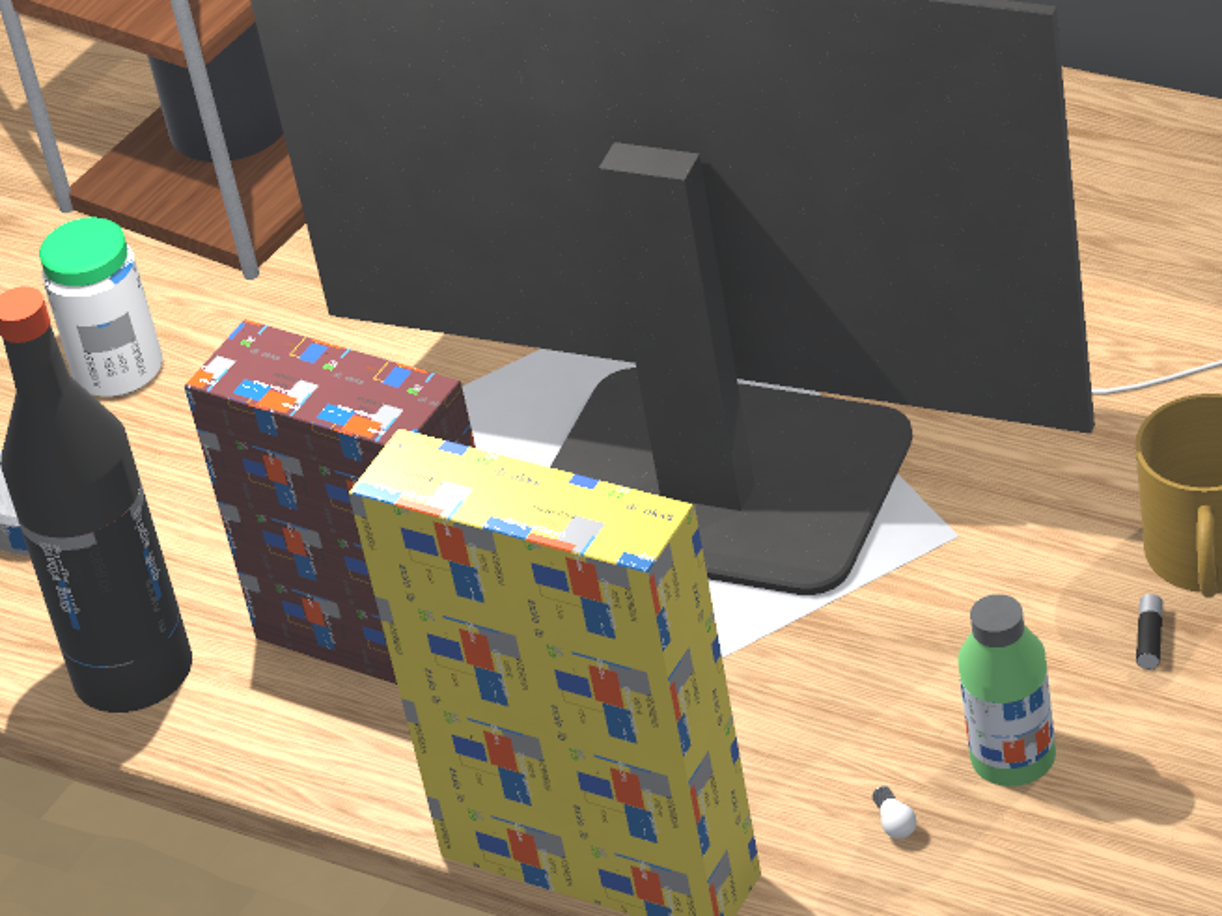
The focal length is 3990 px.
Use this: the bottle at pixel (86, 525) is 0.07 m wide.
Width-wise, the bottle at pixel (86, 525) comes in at 0.07 m.
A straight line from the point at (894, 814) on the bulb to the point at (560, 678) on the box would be 0.23 m long.
